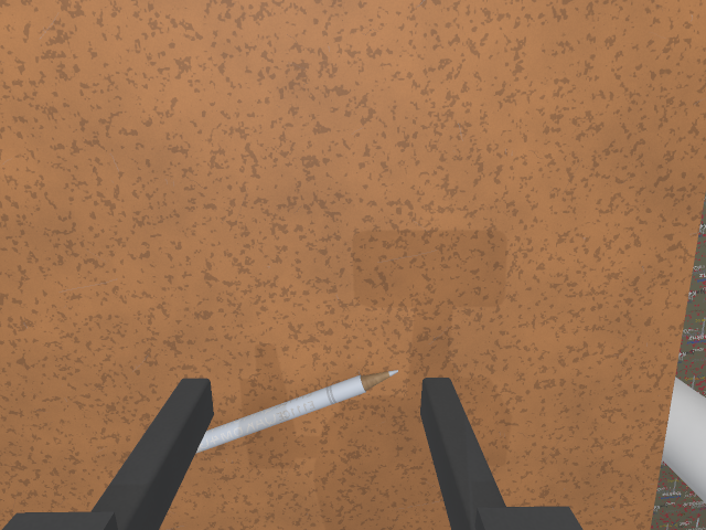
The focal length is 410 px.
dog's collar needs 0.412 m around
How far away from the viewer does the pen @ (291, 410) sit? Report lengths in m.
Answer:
0.25 metres
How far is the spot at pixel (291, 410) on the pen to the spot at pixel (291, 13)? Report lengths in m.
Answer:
0.217 metres
